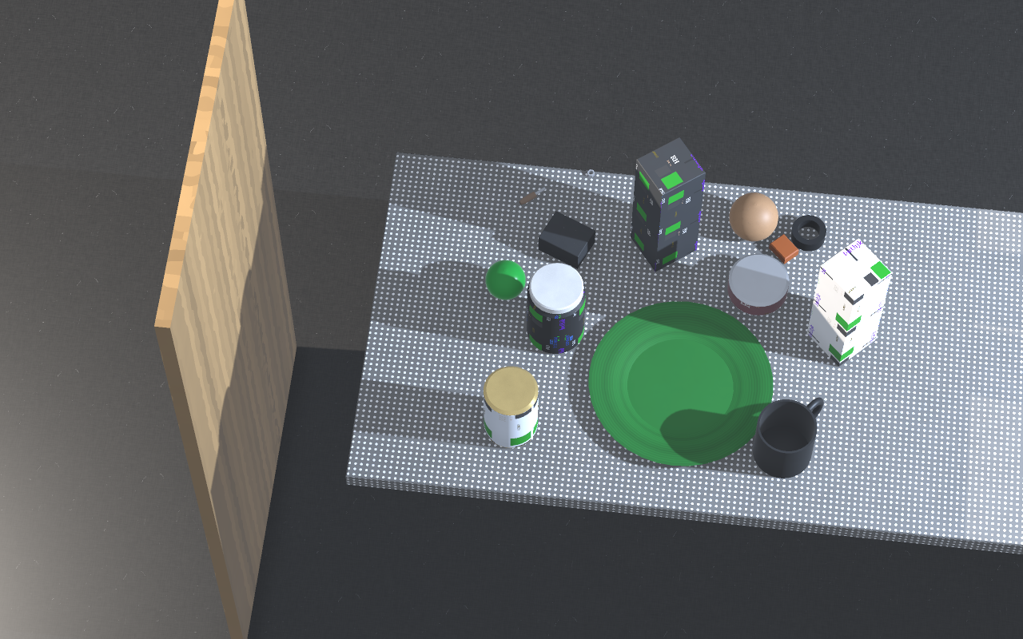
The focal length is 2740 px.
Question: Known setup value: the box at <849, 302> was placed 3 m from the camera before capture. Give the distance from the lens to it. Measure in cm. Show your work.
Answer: Distance = 300.0 cm (given)
So the depth is 300.0 cm.
